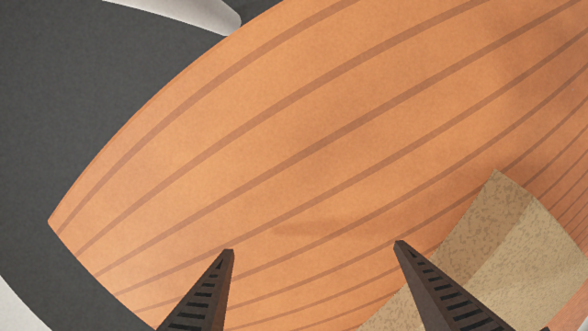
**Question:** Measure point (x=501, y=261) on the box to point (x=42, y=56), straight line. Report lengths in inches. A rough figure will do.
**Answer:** Approx. 60 inches.

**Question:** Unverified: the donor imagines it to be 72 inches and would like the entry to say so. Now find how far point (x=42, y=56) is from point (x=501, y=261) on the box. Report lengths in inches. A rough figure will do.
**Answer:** Approx. 60 inches.

